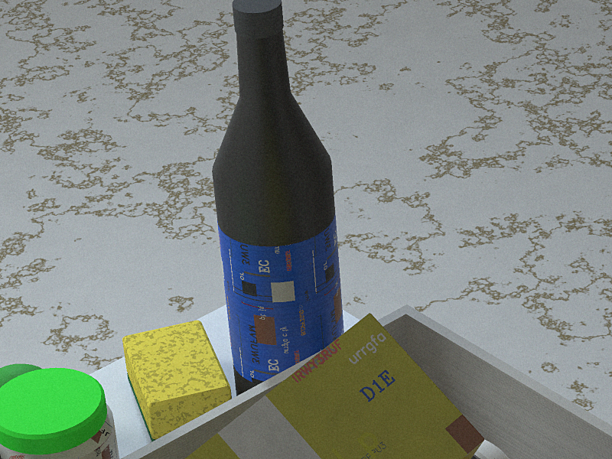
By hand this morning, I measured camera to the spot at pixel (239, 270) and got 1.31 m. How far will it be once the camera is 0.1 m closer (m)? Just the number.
1.21

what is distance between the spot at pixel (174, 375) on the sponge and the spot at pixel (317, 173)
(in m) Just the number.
0.19

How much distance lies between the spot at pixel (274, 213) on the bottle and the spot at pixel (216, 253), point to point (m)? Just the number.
1.61

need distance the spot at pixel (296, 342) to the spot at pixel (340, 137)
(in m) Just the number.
1.82

